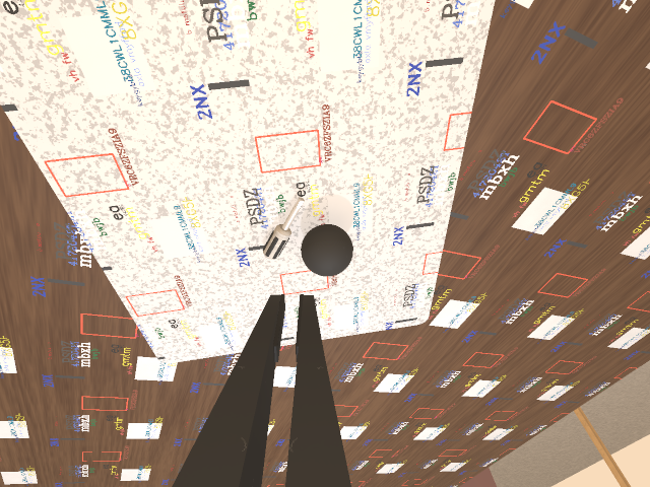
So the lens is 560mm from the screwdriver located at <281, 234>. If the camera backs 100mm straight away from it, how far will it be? That comes to 660mm.
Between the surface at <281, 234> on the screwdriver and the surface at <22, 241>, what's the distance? 346mm
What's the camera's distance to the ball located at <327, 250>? 536mm from the camera.
